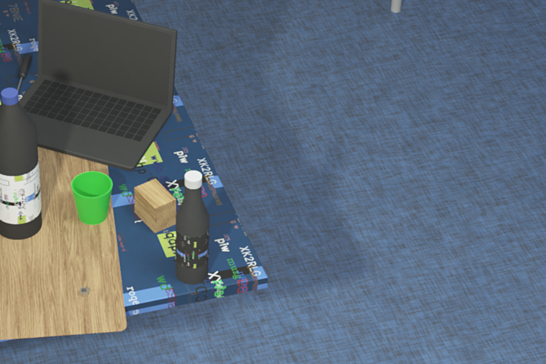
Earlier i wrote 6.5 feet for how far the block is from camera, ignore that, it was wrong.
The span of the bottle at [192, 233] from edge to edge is 0.2 feet.
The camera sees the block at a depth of 10.2 feet.
